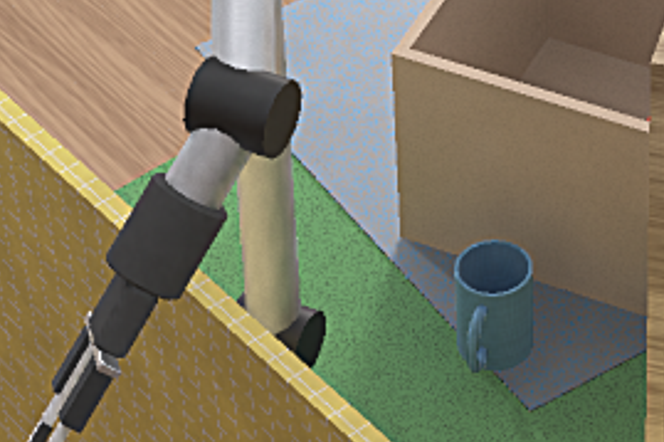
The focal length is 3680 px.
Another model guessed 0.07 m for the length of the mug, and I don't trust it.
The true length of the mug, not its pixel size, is 0.11 m.
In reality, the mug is 0.06 m wide.
